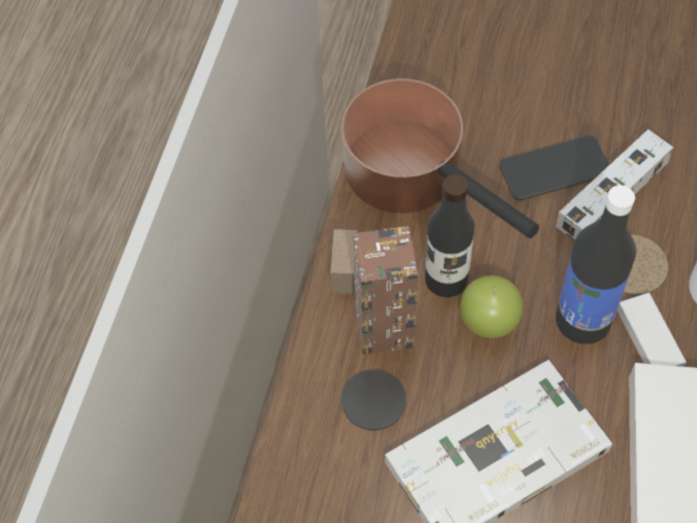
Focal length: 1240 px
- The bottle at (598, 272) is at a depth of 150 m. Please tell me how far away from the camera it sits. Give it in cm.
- I think there's been a mix-up: it looks like 149 centimeters, not 150 m.
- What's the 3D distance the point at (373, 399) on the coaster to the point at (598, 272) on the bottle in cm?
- roughly 34 centimeters
